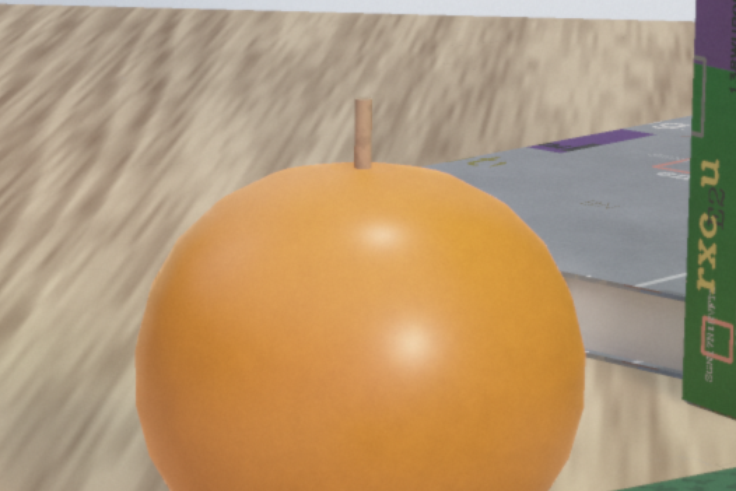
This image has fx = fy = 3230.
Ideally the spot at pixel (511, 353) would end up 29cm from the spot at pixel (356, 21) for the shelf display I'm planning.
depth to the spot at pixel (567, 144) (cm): 74
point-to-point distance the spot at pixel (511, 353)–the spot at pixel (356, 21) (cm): 59.4
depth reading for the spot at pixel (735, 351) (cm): 56.3
